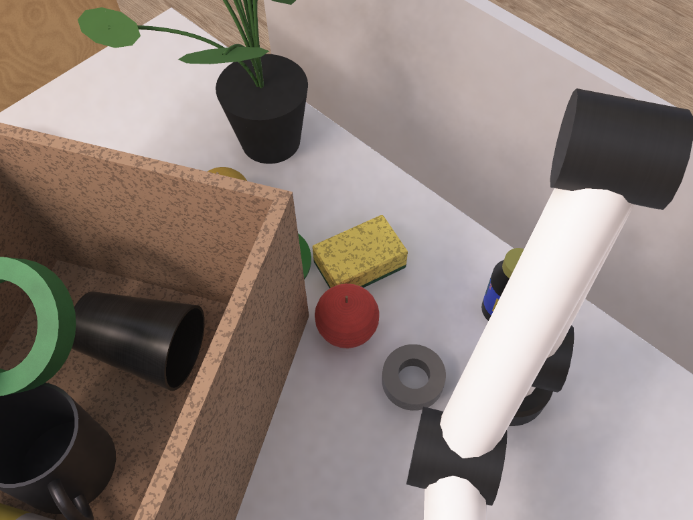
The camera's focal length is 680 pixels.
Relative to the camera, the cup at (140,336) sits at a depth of 633mm.
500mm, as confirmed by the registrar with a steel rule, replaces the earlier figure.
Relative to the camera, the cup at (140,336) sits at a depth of 500mm.
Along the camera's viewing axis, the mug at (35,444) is 520mm out.
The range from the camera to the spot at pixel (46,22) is 850mm.
